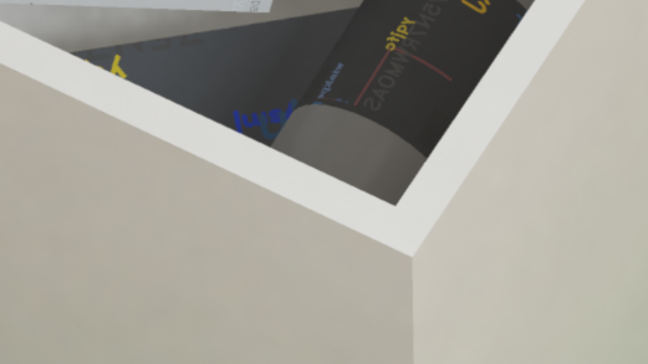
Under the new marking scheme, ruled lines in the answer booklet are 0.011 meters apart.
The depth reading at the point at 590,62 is 1.6 meters.
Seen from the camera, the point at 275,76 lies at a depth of 1.8 meters.
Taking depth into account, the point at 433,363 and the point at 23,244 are 0.1 meters apart.
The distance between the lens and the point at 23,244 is 1.6 meters.
